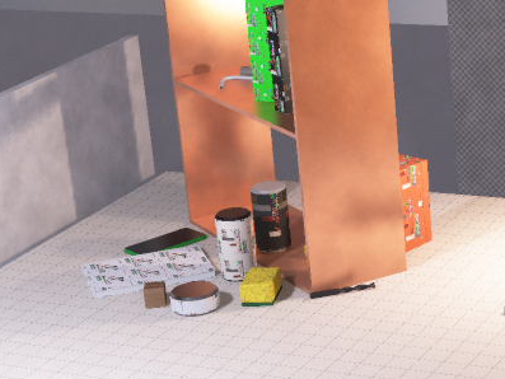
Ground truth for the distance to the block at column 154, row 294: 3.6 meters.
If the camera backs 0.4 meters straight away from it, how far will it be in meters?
Going by the figure you gave, it's 4 meters.
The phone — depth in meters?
Depth: 3.95 meters.
